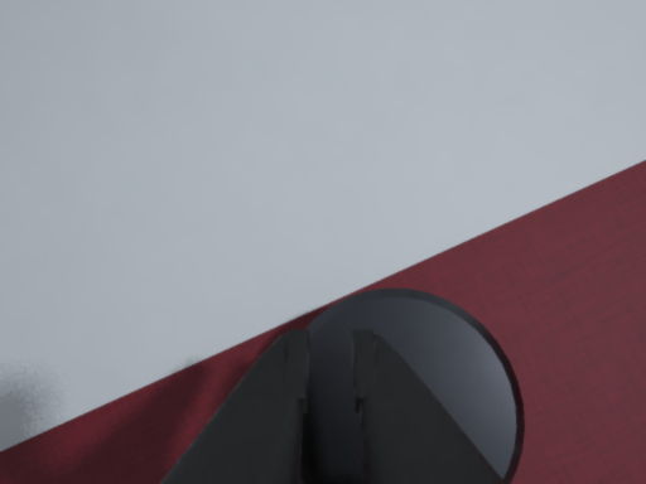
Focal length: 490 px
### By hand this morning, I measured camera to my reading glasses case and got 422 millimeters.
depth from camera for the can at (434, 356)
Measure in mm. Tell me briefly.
Maybe 168 millimeters.

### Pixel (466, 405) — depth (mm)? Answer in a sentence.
The camera is 163 millimeters from pixel (466, 405).

